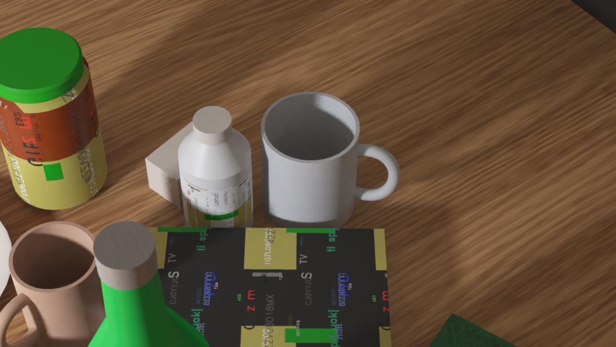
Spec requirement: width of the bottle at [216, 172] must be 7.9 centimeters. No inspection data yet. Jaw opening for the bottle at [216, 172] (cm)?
5.7cm.

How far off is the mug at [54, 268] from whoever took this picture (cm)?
86cm.

